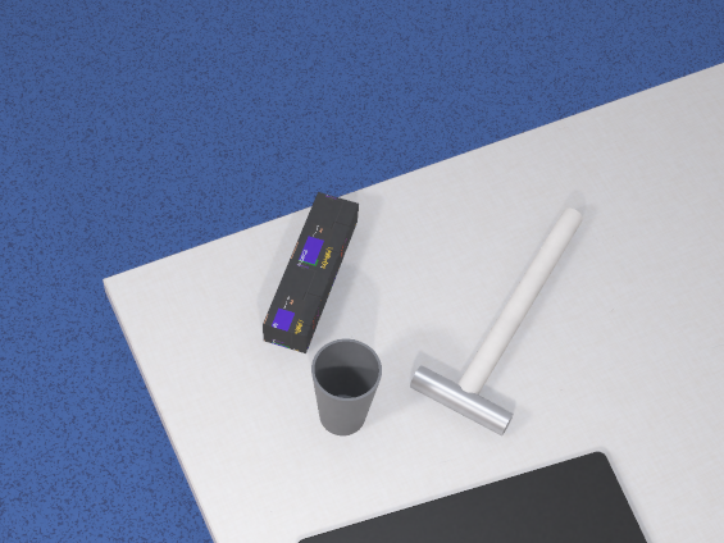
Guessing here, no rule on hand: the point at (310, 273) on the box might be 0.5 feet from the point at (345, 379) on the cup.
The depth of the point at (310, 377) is 4.5 feet.
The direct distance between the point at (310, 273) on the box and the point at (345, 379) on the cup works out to 0.4 feet.
